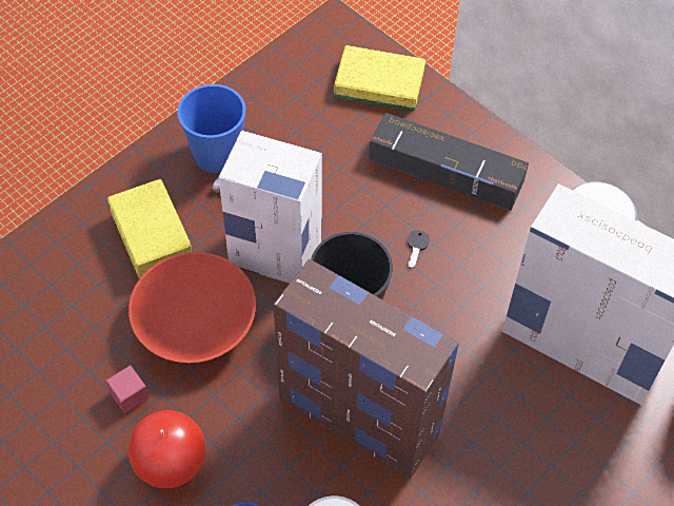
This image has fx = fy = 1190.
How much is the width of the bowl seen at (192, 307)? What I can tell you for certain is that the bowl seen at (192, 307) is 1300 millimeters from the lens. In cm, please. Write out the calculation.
Depth ≈ 130.0 cm, as given
Endpoints: (129, 307), (255, 307)
Span in pixels = 255 - 129 = 126 px
Actual span = depth * span in pixels / focal length = 130.0 * 126 / 1190 = 13.8 cm
